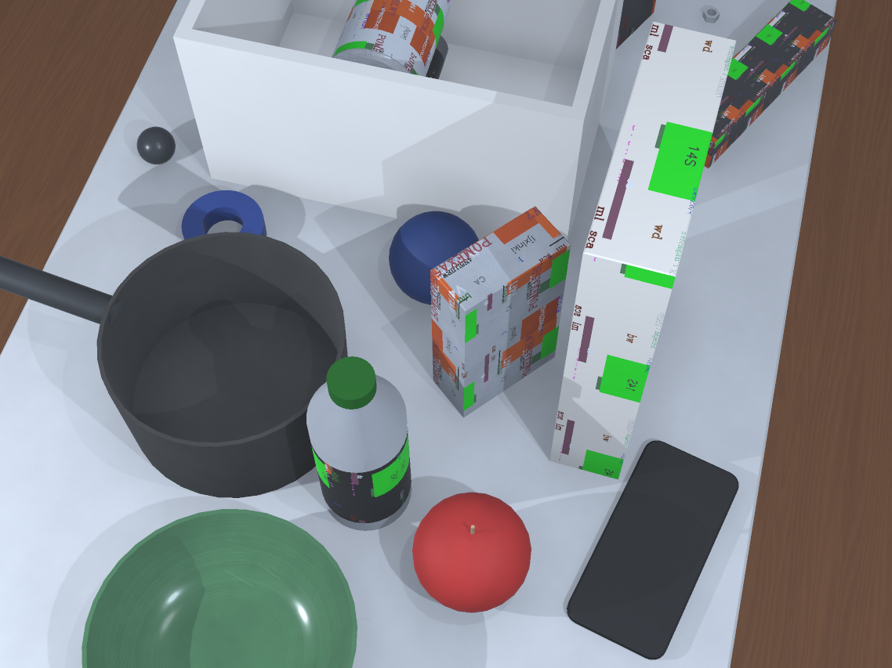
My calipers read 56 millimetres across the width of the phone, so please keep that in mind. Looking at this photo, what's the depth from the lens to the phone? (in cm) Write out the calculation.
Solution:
Real size ≈ 5.6 cm (from the question)
Opposite edges: (606, 525), (701, 571)
Apparent size = √((701 - 606)² + (571 - 525)²) = 106 px
Focal length ≈ 1300 px
Depth = focal length × real size / apparent size = 1300 × 5.6 / 106 = 68.7 cm
